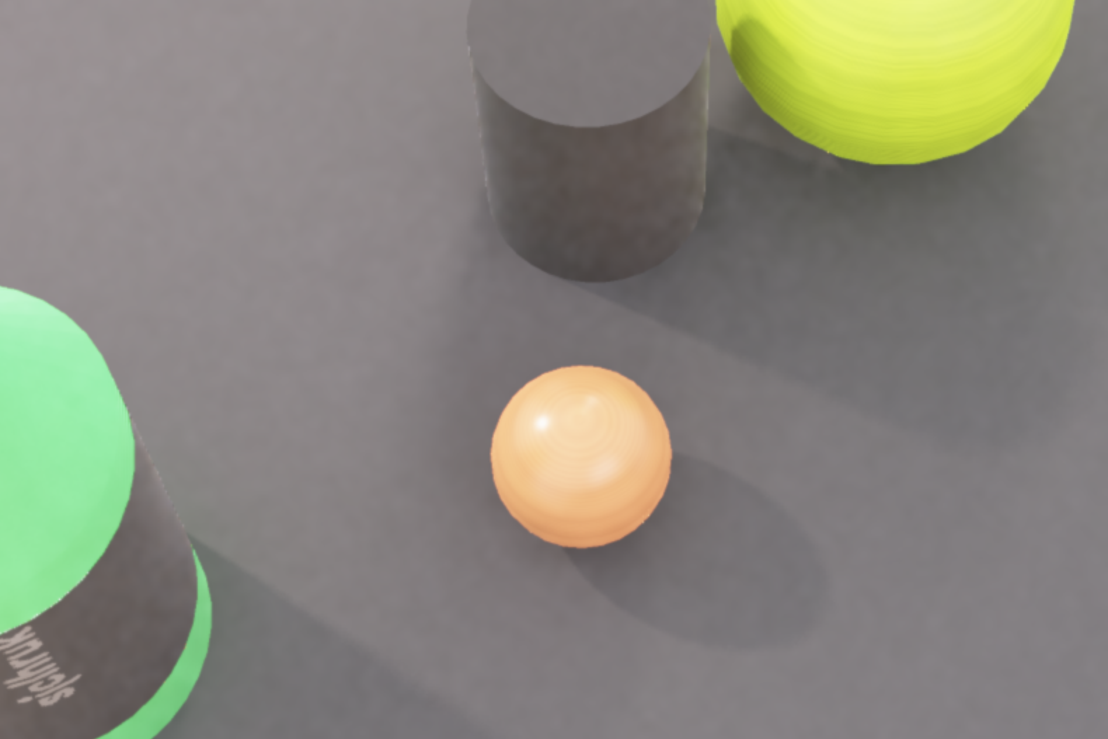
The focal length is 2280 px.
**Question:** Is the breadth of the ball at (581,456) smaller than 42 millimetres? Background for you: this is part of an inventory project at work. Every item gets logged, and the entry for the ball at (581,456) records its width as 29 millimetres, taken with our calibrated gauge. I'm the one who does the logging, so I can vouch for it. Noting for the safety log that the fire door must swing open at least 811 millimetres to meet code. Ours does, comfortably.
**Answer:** Yep

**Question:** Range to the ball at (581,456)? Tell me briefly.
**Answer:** Along the camera's viewing axis, the ball at (581,456) is 366 millimetres out.

